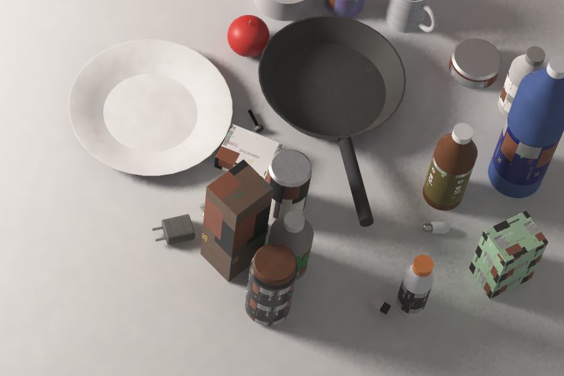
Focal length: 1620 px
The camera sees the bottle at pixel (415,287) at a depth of 2.4 m.
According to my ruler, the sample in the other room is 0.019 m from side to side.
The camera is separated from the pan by 2.7 m.
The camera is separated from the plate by 2.6 m.
